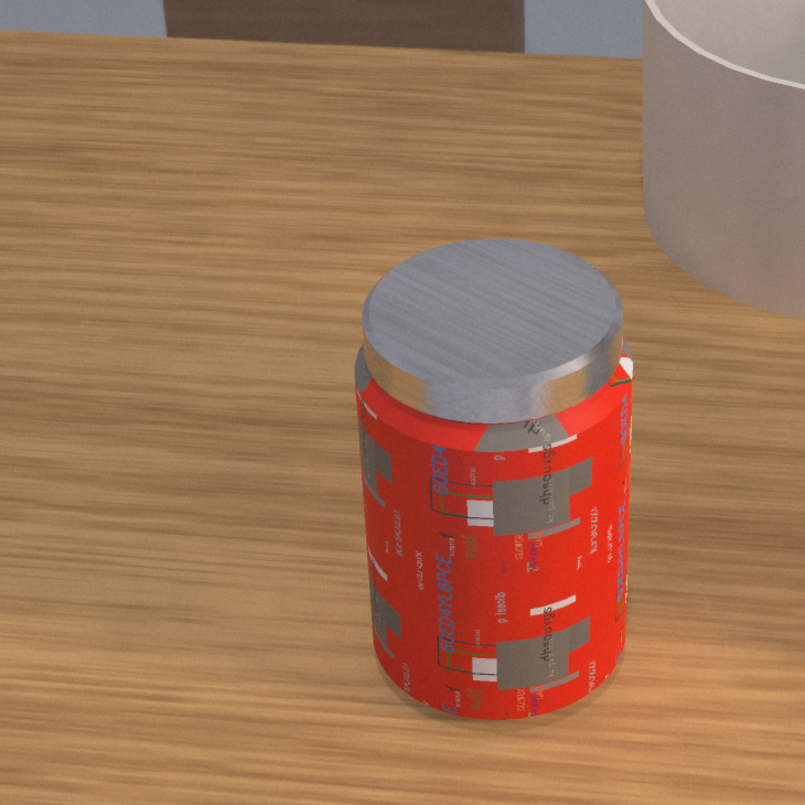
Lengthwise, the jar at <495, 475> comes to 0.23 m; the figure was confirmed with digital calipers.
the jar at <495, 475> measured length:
0.23 m
